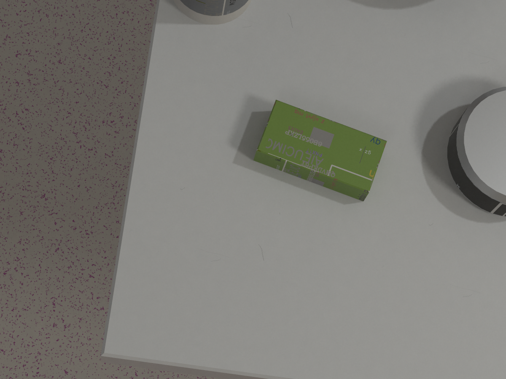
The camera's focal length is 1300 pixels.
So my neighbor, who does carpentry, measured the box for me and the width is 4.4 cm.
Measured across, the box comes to 4.4 cm.
